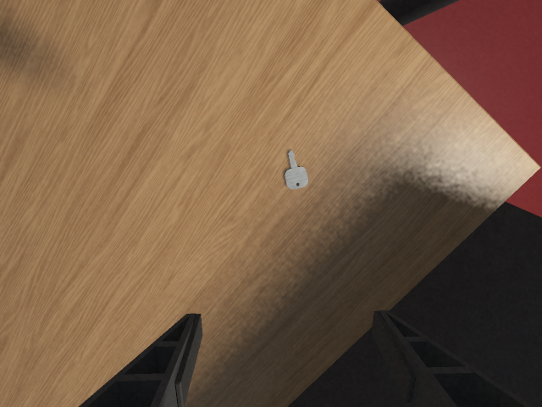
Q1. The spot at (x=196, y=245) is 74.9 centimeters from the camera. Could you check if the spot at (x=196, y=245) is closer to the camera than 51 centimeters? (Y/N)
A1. N.

